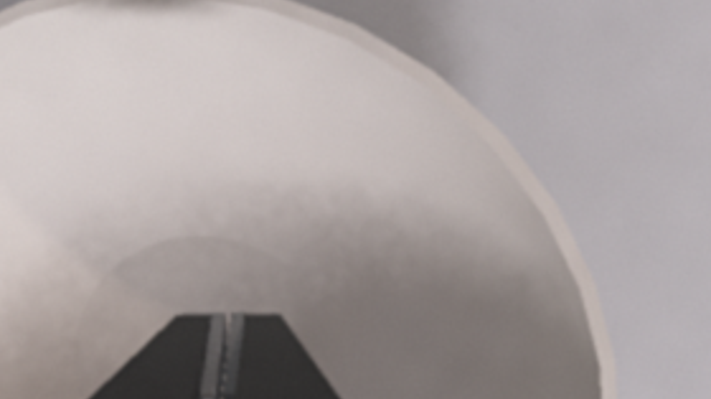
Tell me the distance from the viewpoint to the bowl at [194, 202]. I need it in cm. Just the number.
19.2

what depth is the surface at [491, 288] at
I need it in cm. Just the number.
17

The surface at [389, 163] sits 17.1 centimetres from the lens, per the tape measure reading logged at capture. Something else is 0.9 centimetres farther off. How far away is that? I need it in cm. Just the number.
18

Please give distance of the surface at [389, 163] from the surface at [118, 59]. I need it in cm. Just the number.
6.4

